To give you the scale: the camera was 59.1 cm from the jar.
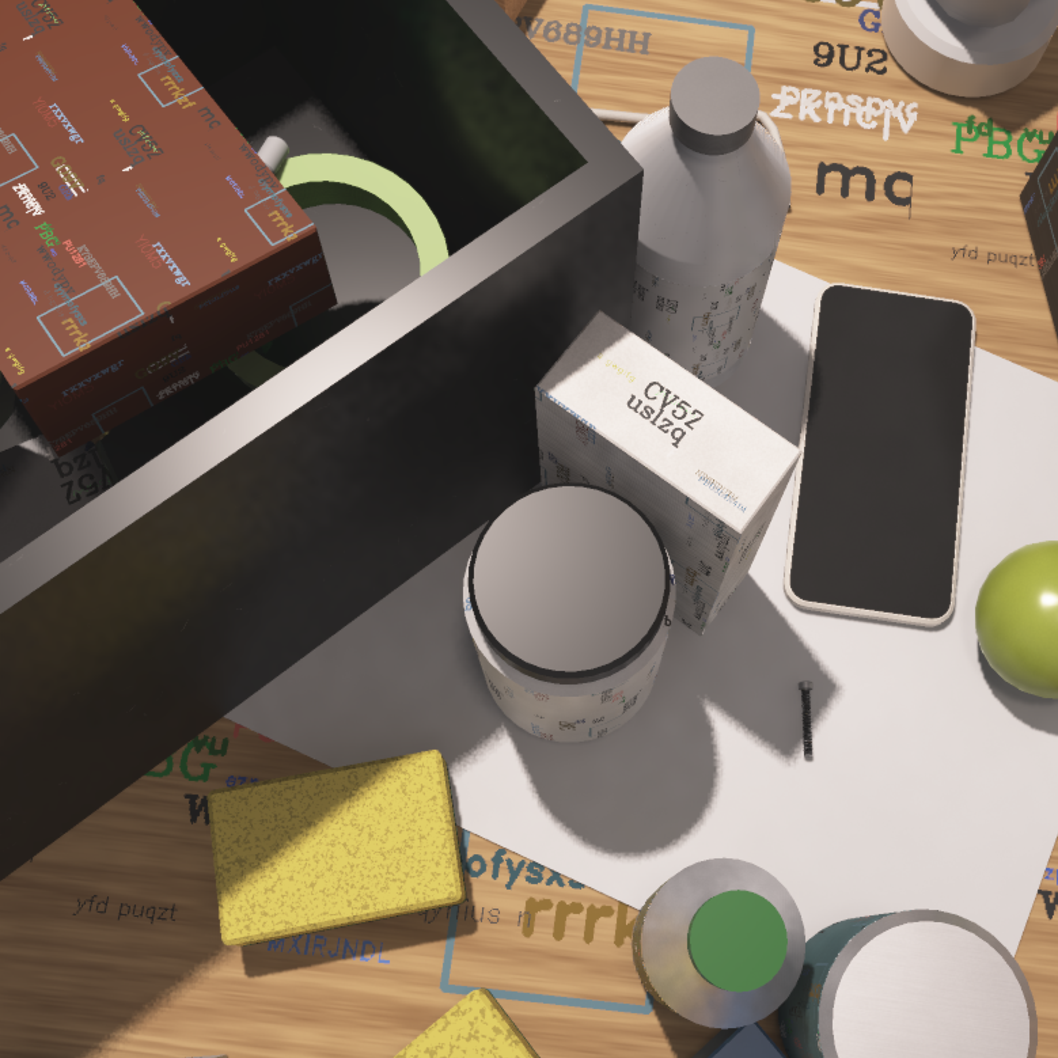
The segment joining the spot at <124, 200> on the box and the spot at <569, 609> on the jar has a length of 22.5 cm.
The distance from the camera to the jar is 59.1 cm.
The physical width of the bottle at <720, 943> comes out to 6.7 cm.
